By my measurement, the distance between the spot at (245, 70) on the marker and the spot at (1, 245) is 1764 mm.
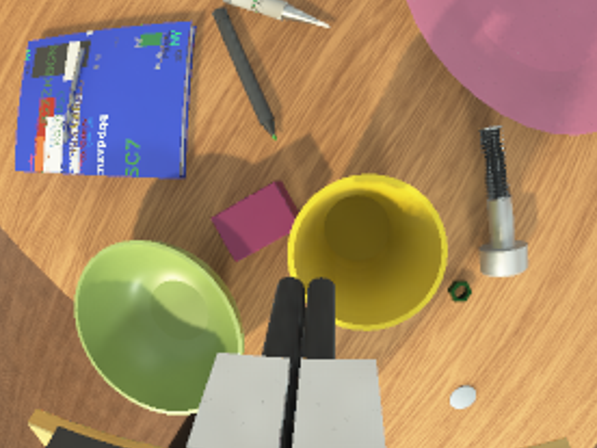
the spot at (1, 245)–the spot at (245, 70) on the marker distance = 1764 mm.
